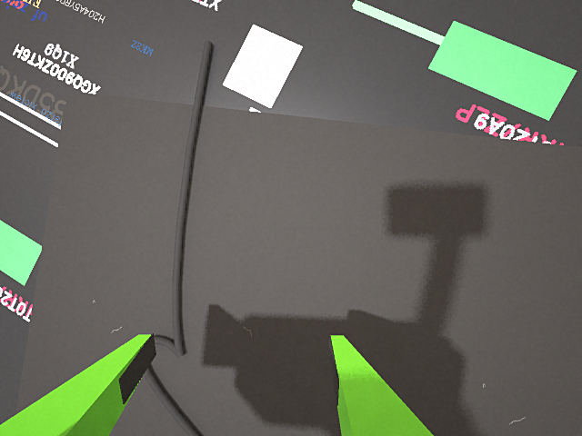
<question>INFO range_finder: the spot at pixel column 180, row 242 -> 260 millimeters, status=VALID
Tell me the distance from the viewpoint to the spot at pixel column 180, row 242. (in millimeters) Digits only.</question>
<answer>260</answer>
